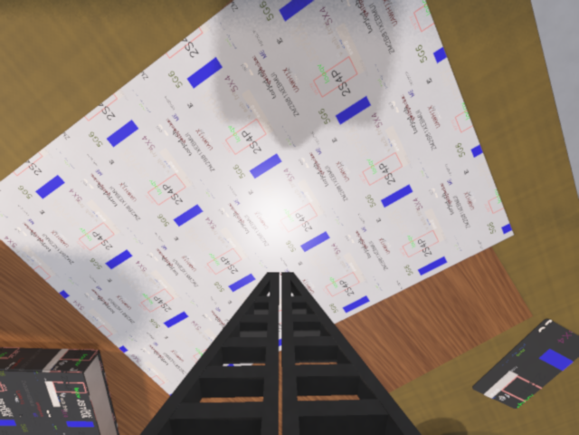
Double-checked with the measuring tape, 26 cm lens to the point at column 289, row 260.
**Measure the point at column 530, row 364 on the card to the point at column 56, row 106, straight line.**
49.8 cm

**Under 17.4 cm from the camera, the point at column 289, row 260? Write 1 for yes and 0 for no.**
0

